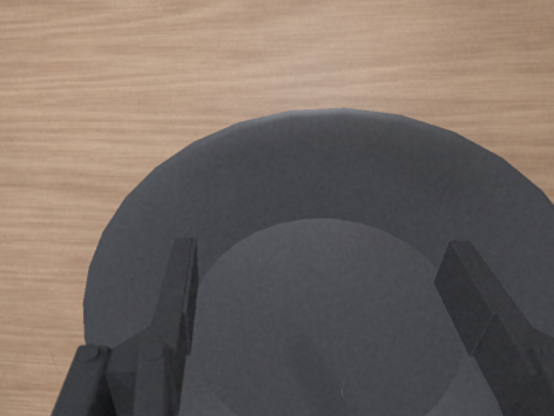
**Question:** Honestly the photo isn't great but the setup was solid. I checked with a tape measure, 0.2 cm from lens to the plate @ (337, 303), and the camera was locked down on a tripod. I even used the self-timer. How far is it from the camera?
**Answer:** 0.2 cm can't be right. It looks like about 0.203 m.

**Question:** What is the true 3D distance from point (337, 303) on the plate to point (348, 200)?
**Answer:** ~0.051 m

